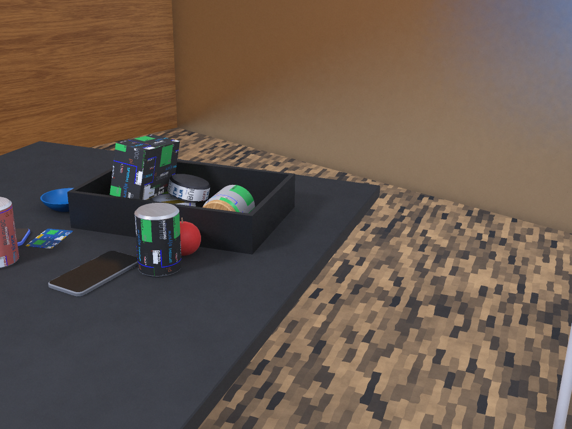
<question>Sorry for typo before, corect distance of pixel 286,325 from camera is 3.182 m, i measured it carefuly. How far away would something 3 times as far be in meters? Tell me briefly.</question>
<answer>Going by the figure you gave, it's 9.546 m.</answer>
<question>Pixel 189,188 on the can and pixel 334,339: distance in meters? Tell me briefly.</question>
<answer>Pixel 189,188 on the can and pixel 334,339 are 1.446 m apart.</answer>
